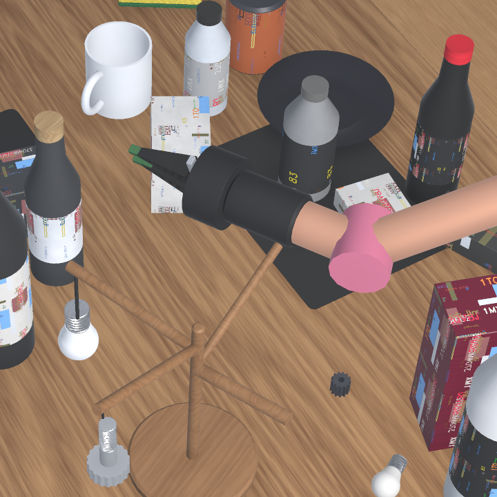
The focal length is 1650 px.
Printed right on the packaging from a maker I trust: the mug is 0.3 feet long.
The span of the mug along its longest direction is 0.3 feet.
